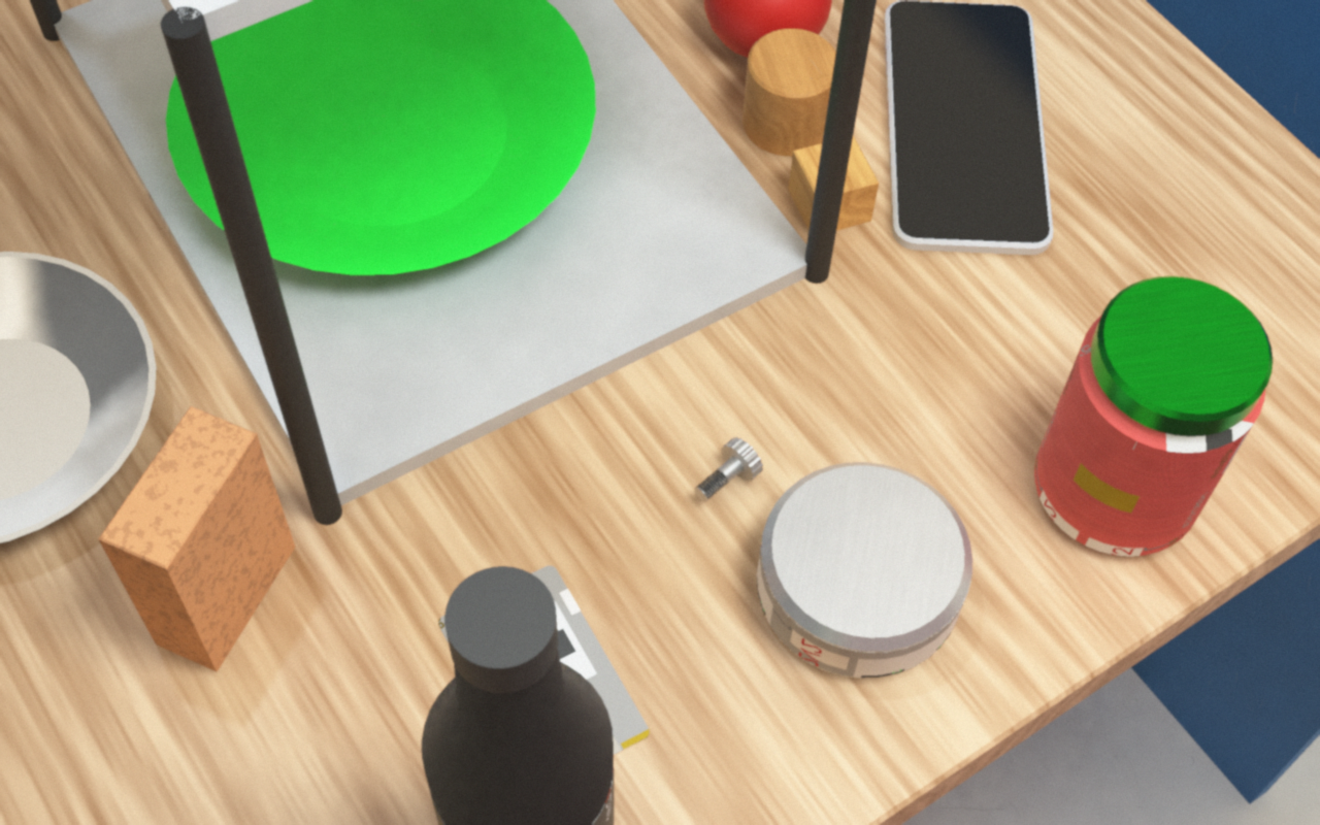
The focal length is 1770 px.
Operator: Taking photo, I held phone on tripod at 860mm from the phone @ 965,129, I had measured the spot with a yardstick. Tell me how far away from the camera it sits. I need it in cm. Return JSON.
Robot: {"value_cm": 86}
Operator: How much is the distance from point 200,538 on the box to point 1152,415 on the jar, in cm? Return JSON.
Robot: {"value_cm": 35.6}
